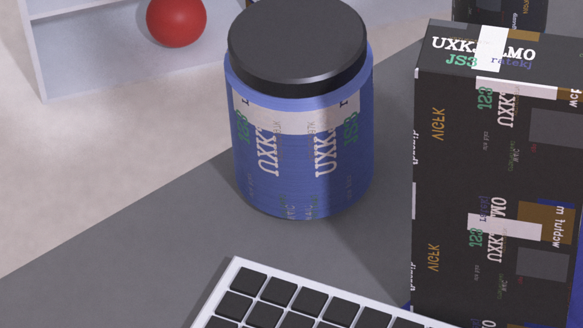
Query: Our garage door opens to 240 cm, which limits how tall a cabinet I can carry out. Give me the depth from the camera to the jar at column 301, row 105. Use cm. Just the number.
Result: 83
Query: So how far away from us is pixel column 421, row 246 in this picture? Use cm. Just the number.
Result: 79.9
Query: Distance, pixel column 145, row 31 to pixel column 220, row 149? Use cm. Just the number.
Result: 25.4
